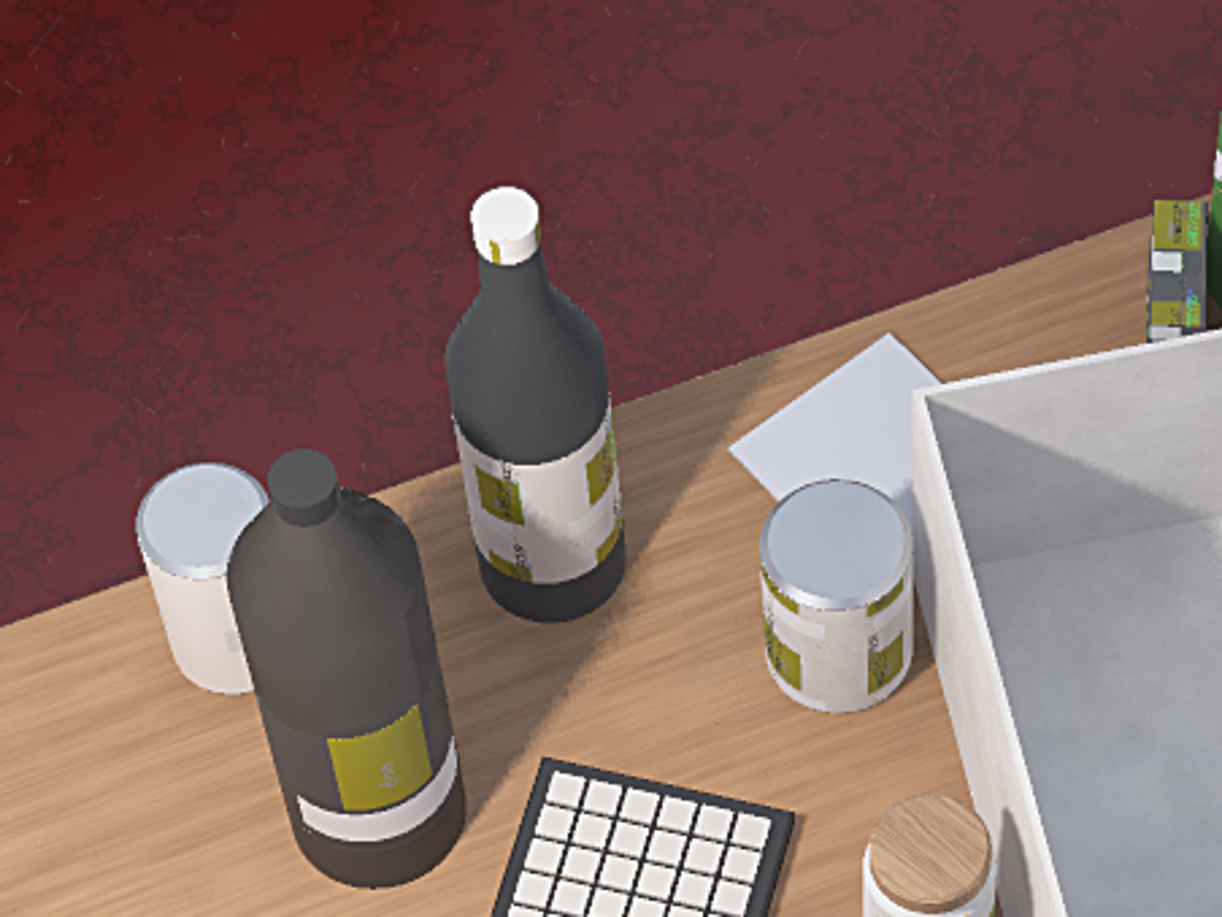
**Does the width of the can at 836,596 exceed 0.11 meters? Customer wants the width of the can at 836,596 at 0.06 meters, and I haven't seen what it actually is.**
no

